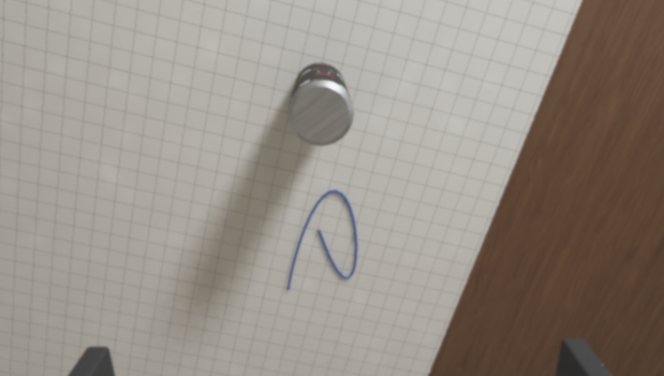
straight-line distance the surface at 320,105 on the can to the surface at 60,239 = 37.5 cm
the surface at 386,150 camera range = 54.6 cm
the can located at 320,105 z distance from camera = 39.3 cm
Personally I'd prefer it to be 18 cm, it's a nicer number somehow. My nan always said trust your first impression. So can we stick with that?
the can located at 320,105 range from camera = 39.3 cm
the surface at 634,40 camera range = 112.7 cm
